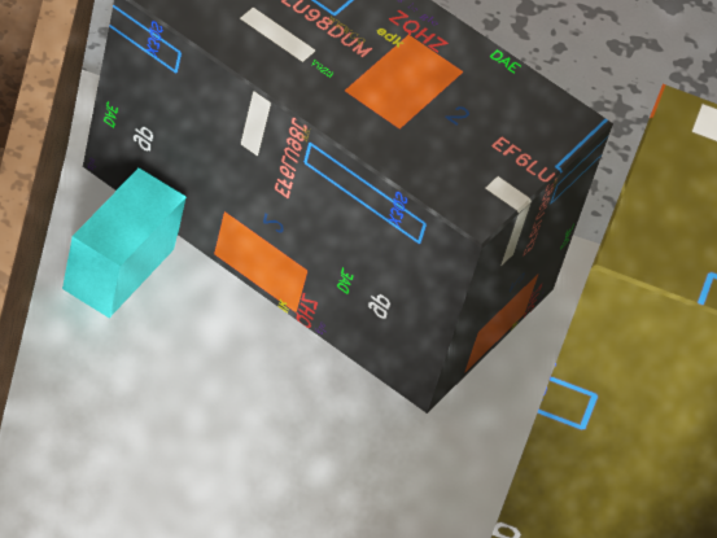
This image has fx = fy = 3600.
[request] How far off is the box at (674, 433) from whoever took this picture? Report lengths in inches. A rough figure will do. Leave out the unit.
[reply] 34
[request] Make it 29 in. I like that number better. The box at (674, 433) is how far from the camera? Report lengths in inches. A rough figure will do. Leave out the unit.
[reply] 34
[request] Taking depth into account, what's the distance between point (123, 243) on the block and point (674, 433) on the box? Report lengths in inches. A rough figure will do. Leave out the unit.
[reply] 9
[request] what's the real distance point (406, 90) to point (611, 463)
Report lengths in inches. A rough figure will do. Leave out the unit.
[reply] 7
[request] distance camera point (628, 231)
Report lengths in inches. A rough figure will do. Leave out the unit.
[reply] 33
